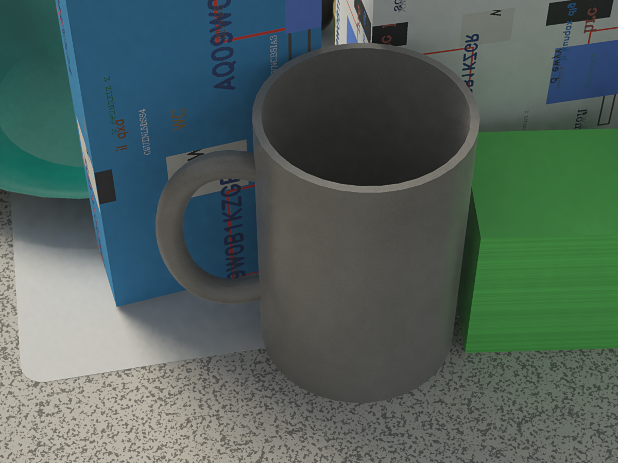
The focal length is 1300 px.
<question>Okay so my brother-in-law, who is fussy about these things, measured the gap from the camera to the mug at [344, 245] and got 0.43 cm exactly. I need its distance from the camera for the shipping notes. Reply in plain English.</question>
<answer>I think there's been a mix-up: it looks like 0.43 metres, not 0.43 cm.</answer>
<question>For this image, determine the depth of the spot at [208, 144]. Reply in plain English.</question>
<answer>Depth: 0.478 metres.</answer>
